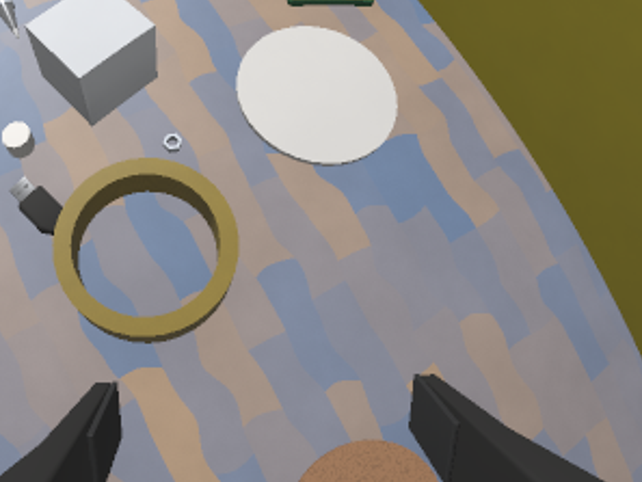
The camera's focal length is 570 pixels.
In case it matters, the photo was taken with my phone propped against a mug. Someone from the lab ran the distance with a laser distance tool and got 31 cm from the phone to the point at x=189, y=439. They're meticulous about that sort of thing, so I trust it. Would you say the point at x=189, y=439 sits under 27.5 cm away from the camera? No
